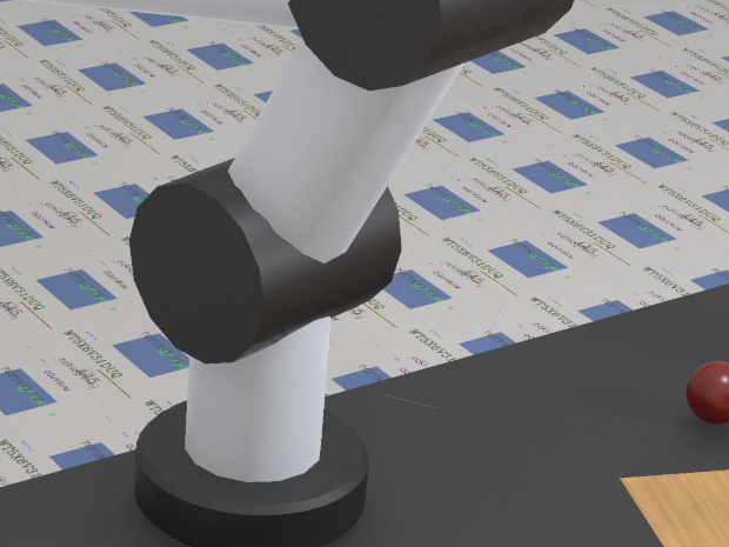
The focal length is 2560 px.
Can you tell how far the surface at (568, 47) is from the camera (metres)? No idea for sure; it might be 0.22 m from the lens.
approximately 3.9 m
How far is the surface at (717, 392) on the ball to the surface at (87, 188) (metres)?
approximately 1.86 m
